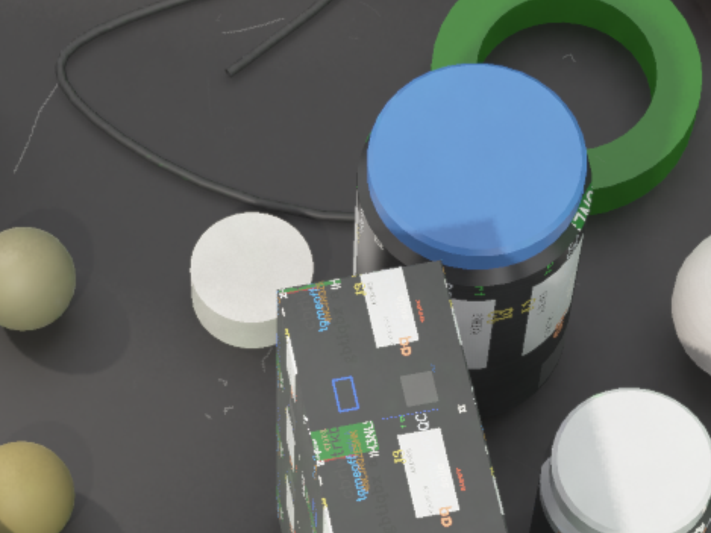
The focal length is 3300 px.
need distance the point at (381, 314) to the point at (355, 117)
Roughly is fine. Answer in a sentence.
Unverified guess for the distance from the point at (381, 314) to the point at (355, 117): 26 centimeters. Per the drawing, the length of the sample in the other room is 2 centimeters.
From the point at (381, 314) to the point at (355, 117) it is 28 centimeters.
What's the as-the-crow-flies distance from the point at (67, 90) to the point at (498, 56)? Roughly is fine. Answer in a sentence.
A string stretched from the point at (67, 90) to the point at (498, 56) would measure 19 centimeters.
